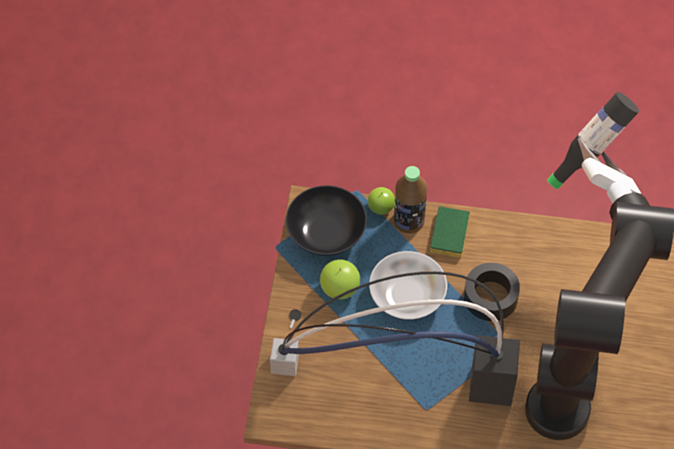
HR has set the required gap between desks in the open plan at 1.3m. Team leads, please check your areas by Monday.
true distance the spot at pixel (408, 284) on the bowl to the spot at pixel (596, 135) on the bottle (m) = 0.5
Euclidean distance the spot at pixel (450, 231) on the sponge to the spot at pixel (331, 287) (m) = 0.3
